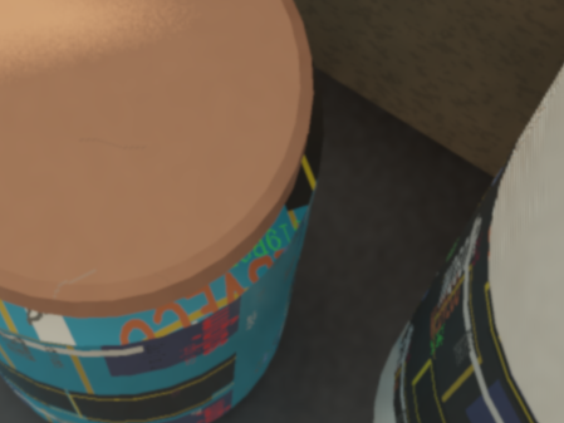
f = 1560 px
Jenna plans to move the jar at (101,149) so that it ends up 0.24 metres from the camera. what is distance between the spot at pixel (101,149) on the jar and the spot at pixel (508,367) 0.064 metres.
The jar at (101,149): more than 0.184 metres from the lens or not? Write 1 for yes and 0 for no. 1
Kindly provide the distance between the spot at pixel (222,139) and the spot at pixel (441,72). 0.123 metres.
